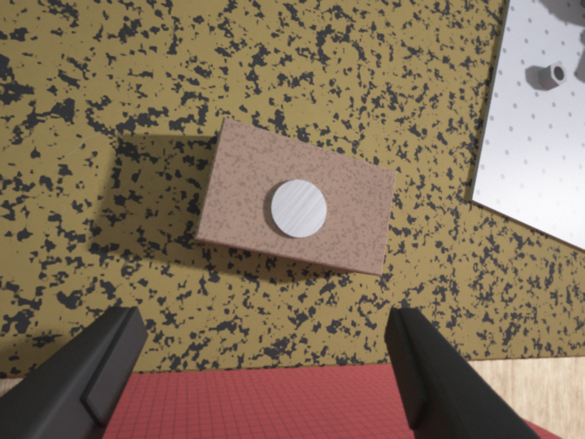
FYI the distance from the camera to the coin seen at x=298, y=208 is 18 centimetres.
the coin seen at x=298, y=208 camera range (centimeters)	18
